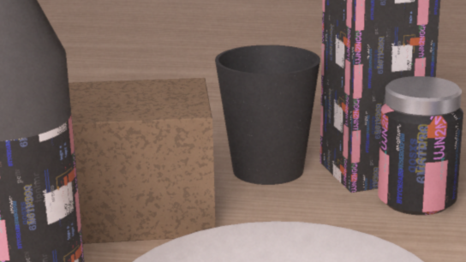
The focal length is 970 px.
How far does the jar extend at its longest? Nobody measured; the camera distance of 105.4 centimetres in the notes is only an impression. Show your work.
Depth ~ 78.0 cm
Opposite edges: (417, 214), (424, 76)
Size in pixels = sqrt((424 - 417)**2 + (214 - 76)**2) = 138 px
Real size = depth * size in pixels / focal length = 78.0 * 138 / 970 = 11.1 cm
